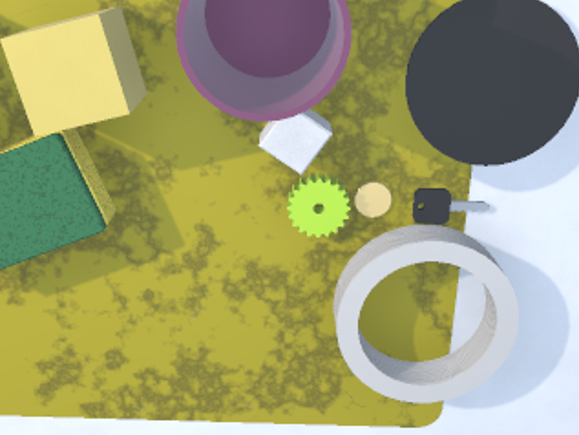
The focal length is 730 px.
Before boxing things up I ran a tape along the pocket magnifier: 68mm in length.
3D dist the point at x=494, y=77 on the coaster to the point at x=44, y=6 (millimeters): 231
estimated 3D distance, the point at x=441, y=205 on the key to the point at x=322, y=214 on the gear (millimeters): 65
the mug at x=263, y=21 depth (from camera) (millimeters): 359
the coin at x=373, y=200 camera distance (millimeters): 396
